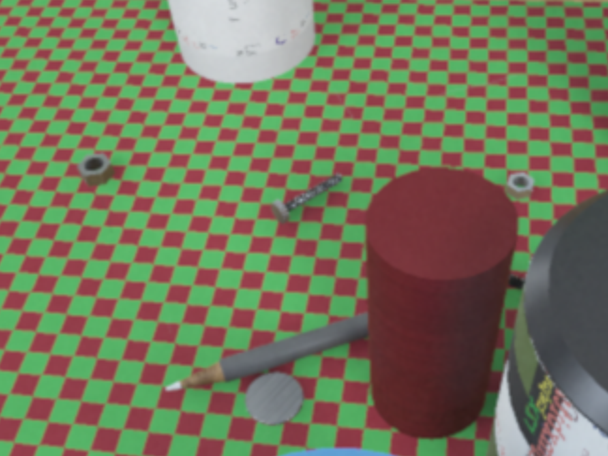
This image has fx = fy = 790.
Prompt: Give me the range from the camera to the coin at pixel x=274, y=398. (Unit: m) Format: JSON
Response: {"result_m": 0.266}

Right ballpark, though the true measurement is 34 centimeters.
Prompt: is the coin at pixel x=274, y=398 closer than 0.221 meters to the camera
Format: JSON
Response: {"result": false}

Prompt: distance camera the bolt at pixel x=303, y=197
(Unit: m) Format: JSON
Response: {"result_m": 0.414}

